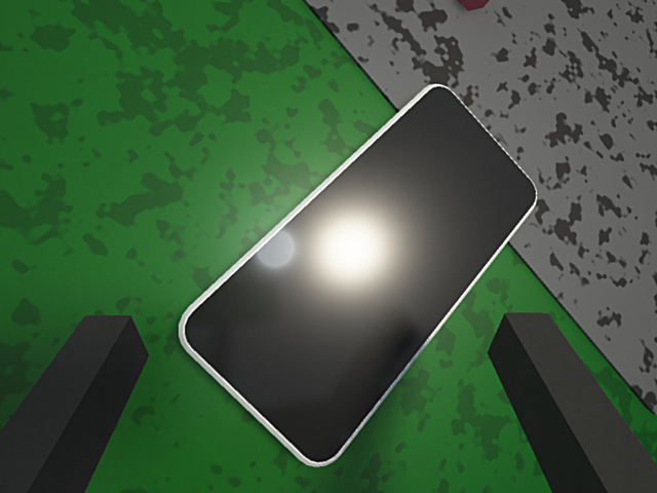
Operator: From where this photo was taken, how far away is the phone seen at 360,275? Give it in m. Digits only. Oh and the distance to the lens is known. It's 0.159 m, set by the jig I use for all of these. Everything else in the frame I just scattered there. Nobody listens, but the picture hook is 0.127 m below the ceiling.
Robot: 0.159
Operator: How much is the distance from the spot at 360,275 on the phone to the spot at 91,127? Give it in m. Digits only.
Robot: 0.134
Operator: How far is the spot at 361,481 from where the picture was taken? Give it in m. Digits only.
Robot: 0.159
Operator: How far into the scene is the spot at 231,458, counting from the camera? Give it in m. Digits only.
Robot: 0.146
